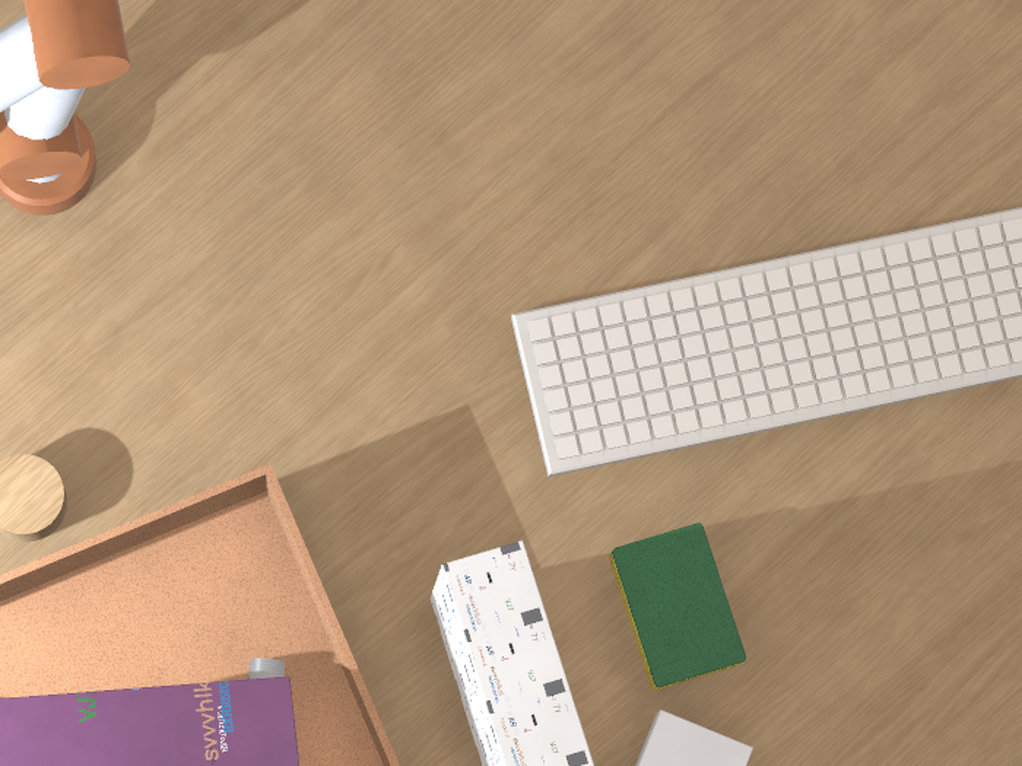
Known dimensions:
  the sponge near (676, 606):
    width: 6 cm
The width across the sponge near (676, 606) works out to 6 cm.
